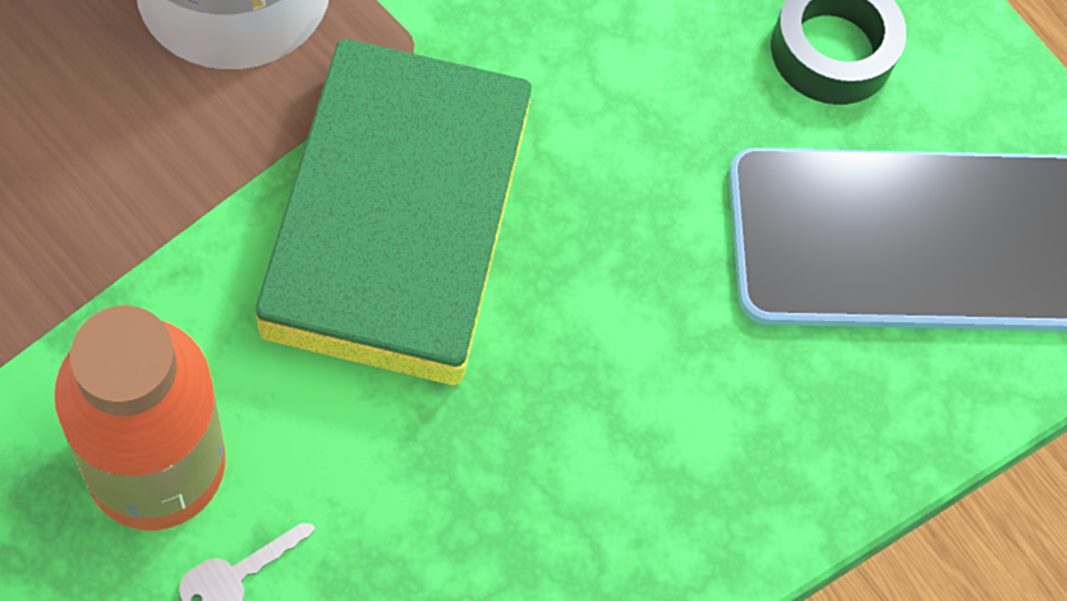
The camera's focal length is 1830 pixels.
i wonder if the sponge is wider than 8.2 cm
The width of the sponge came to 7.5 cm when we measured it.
no
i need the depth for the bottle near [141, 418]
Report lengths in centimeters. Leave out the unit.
54.5
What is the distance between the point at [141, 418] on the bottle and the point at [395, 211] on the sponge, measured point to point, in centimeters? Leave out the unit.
13.9
